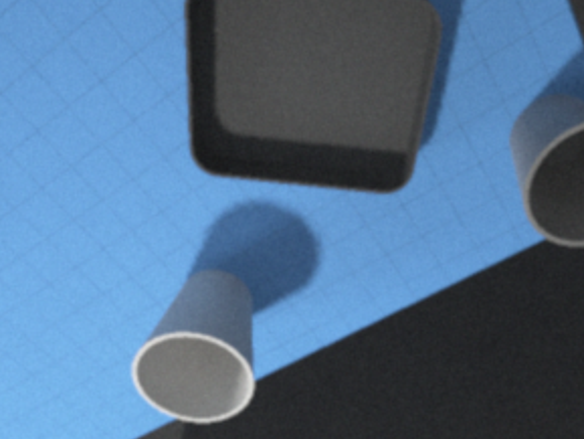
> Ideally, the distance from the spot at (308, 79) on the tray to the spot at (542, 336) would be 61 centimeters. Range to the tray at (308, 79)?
roughly 40.7 centimeters
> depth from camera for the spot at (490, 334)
roughly 84.1 centimeters
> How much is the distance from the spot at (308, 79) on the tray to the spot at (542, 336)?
roughly 56.4 centimeters
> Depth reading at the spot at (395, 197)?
roughly 44.4 centimeters
